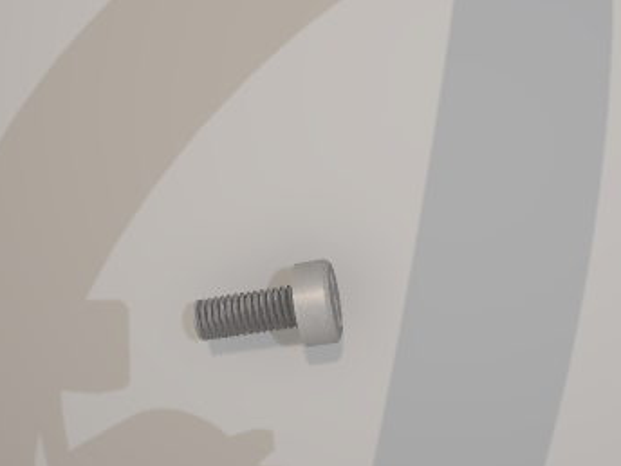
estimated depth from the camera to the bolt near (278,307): 252 mm
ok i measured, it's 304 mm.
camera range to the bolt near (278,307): 304 mm
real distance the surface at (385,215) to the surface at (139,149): 154 mm
